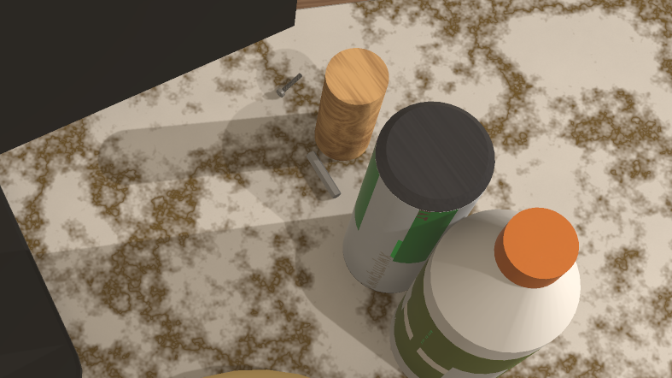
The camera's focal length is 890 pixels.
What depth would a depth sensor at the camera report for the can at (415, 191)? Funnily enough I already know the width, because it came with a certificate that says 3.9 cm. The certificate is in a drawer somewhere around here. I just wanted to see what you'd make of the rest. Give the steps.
Real span = 3.9 cm, as given
Opposite edges: (368, 166), (454, 224)
Span in the image = √((454 − 368)² + (224 − 166)²) = 104 px
Distance = focal length × real span / span in the image = 890 × 3.9 / 104 = 33.4 cm
